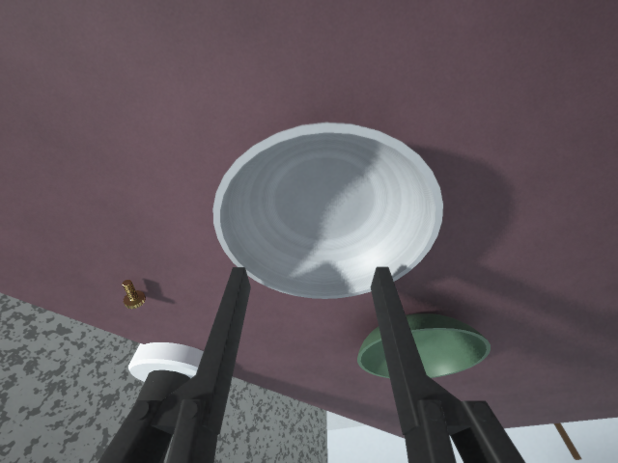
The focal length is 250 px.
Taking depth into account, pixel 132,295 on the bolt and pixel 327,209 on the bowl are 16.7 centimetres apart.
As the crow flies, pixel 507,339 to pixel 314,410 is 67.4 centimetres.
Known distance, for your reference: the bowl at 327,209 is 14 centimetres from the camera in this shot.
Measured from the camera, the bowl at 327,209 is 14 centimetres away.
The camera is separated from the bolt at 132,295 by 19.4 centimetres.
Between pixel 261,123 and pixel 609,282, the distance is 27.2 centimetres.
